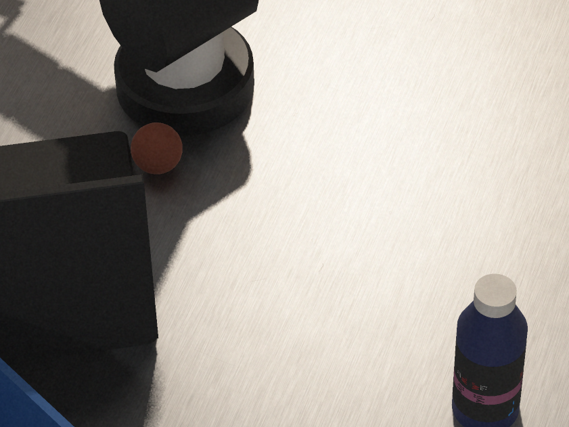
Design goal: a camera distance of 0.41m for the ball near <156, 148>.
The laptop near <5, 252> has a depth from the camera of 1.58m.
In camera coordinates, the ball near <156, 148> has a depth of 1.79m.
